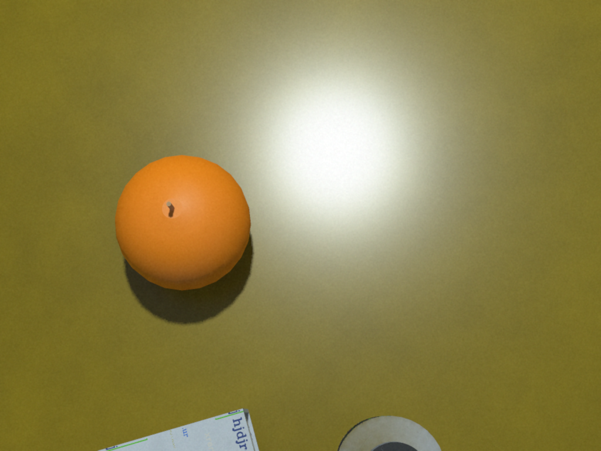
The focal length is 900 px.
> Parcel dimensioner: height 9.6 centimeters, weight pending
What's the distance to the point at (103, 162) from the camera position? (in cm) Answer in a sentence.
It's 55.4 centimeters away.
